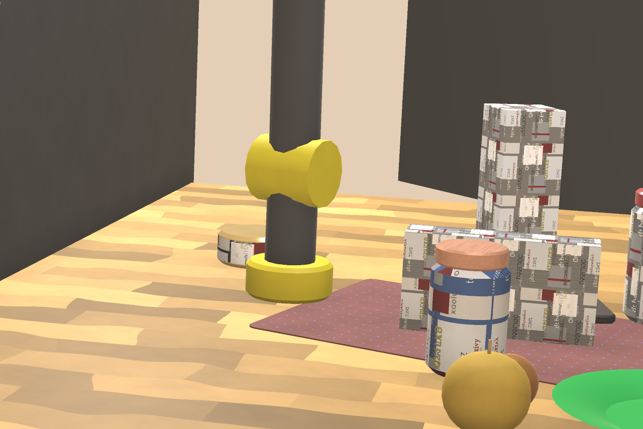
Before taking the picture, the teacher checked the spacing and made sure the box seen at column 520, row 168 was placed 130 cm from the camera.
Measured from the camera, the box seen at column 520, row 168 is 130 cm away.
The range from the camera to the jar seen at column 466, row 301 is 94.4 cm.
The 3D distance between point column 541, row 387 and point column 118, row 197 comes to 69.1 cm.
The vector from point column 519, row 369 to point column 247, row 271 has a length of 39.3 cm.
